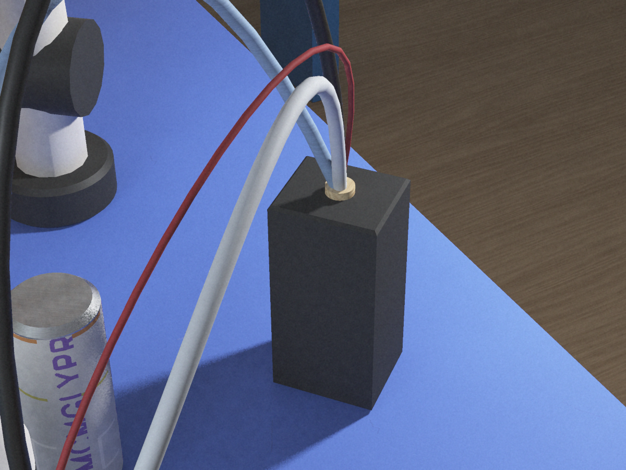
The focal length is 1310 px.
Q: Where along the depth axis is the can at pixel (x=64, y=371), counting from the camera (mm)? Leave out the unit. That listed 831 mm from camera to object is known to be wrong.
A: 695
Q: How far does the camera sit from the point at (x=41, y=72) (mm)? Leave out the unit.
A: 893
